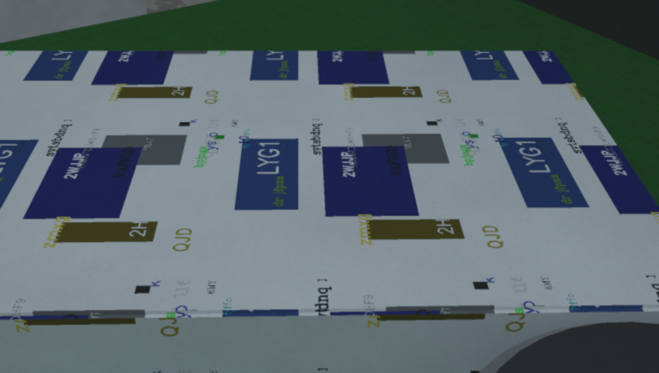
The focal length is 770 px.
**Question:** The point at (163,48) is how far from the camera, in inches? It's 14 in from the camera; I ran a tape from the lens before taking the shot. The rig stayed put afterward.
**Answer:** 14

